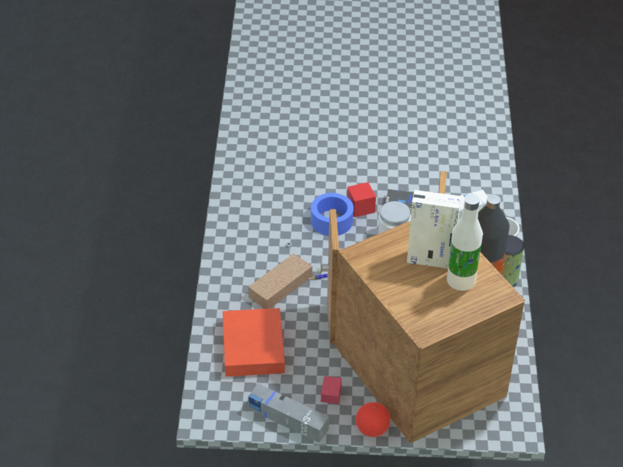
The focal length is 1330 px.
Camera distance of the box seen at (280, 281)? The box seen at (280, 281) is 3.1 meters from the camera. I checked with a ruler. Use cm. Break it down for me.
Depth = 310.0 cm (your figure)
So the depth is 310.0 cm.
